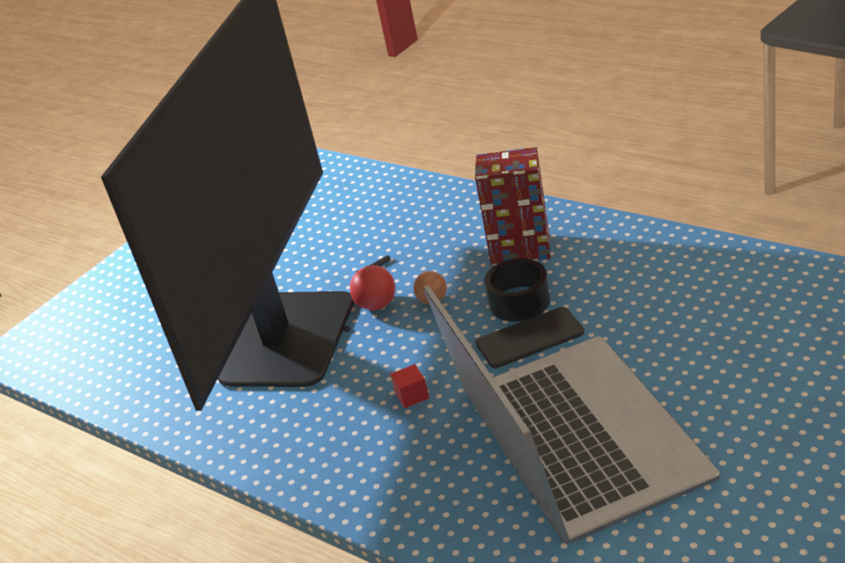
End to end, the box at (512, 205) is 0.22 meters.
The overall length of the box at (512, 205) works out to 0.22 meters.
